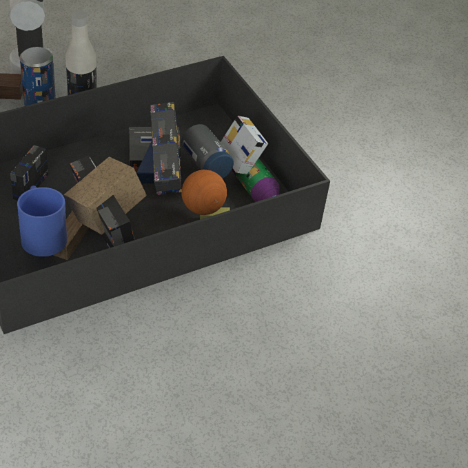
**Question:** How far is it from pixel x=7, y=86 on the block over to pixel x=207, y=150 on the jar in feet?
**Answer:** 1.6ft

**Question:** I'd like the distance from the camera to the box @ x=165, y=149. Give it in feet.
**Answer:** 5.4ft

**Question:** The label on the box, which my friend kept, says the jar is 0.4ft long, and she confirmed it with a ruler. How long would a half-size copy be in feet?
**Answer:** 0.2ft

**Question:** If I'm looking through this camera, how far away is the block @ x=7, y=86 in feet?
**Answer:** 6.7ft

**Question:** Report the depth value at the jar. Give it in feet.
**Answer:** 5.9ft

